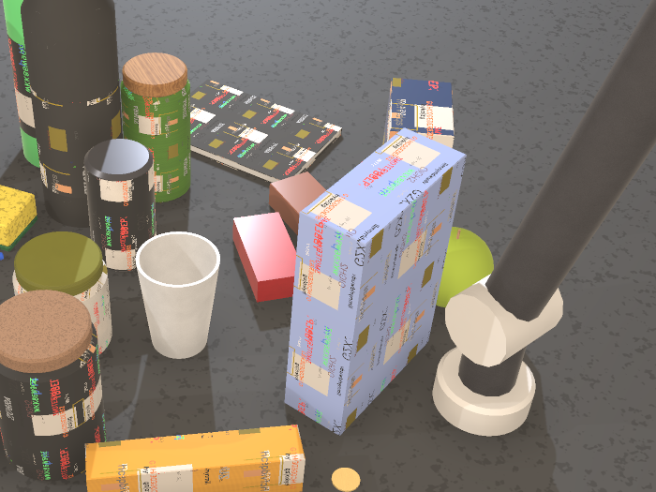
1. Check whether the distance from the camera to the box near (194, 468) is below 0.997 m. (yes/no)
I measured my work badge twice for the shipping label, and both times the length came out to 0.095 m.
Yes.
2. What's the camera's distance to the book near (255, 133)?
Approx. 1.246 m.
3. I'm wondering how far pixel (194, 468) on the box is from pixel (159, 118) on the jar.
Approx. 0.396 m.
